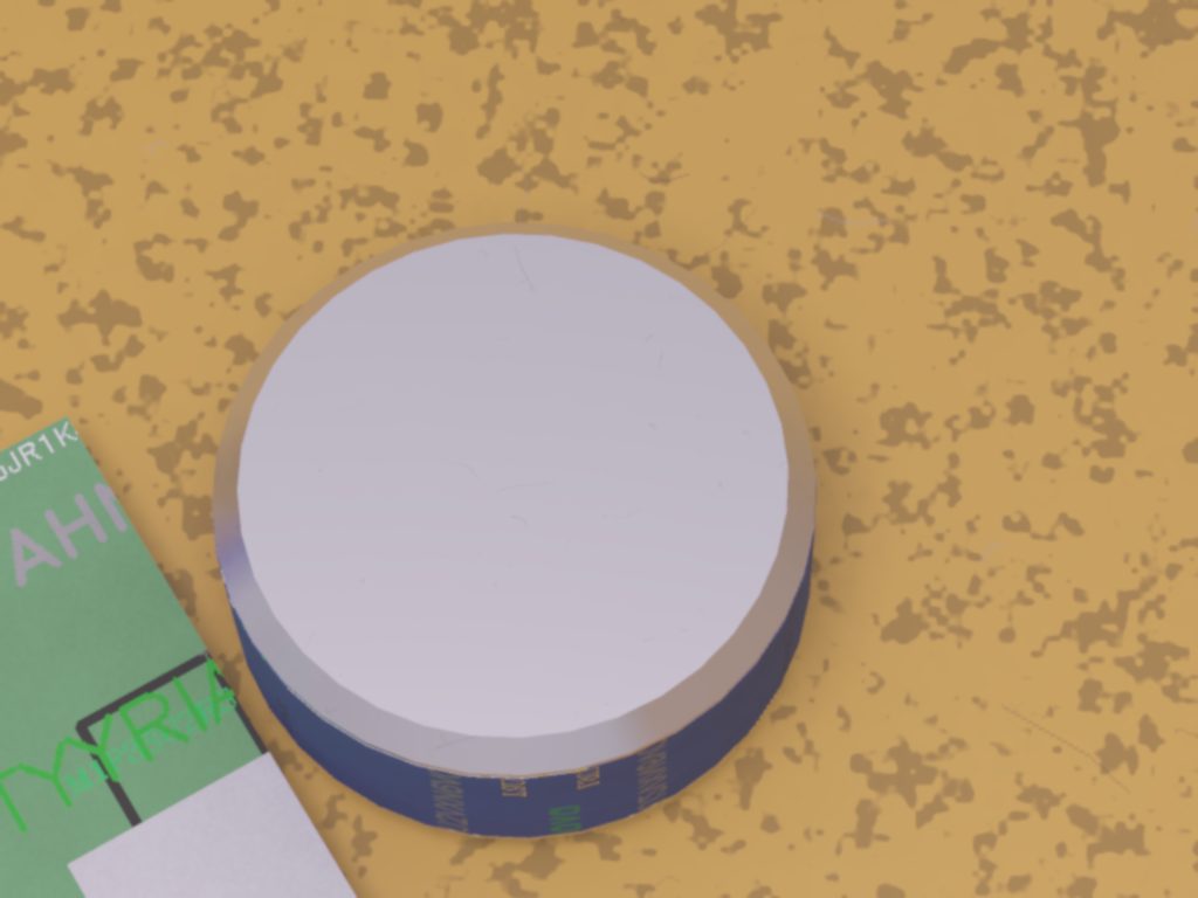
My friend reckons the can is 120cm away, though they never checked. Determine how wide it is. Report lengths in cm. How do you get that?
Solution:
Distance ≈ 56.7 cm
Opposite edges: (213, 521), (813, 540)
Size in pixels = sqrt((813 - 213)^2 + (540 - 521)^2) = 600 px
Focal length ≈ 4060 px
Physical size = distance * size in pixels / focal length = 56.7 * 600 / 4060 = 8.4 cm
